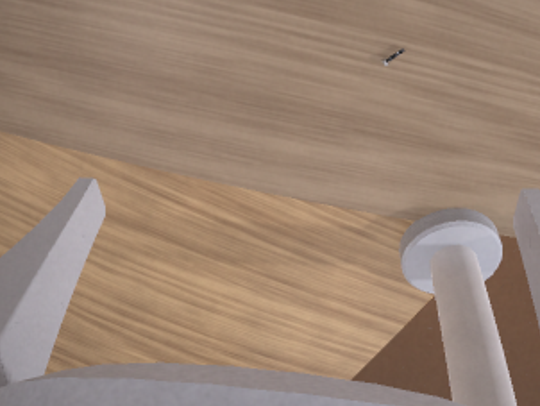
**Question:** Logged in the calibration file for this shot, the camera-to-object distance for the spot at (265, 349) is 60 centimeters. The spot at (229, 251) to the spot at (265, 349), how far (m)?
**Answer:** approximately 0.151 meters

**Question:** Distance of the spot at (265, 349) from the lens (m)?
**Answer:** 0.6 meters

